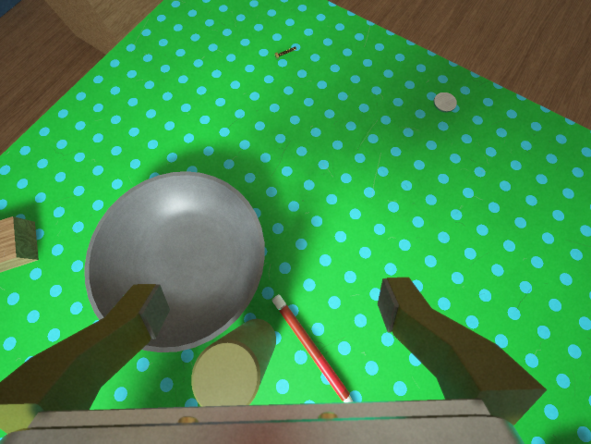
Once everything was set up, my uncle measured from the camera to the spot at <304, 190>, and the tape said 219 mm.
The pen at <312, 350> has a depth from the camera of 182 mm.
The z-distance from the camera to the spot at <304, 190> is 219 mm.
